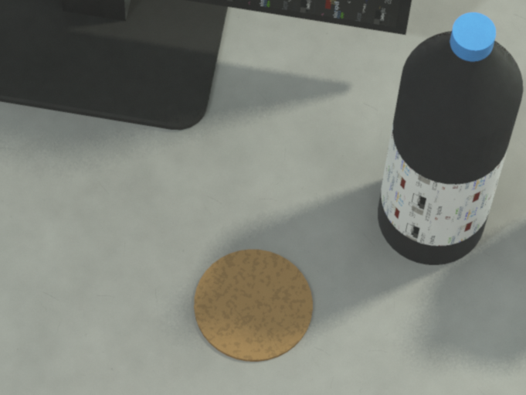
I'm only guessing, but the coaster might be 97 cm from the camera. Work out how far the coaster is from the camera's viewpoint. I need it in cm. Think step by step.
True span: about 9.4 cm
Edges: (194, 305), (312, 305)
Span in the image = 312 - 194 = 118 px
Focal length: about 2170 px
Depth = focal length * true span / span in the image = 2170 * 9.4 / 118 = 172.9 cm
